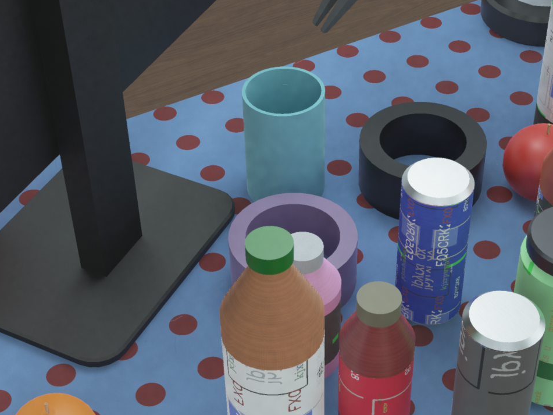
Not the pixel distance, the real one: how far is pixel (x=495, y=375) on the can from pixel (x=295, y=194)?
28.2 centimeters
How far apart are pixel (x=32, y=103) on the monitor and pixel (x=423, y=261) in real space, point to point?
30.9 centimeters
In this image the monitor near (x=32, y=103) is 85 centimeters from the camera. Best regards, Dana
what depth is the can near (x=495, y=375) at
76 centimeters
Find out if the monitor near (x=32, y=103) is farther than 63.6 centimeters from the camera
yes
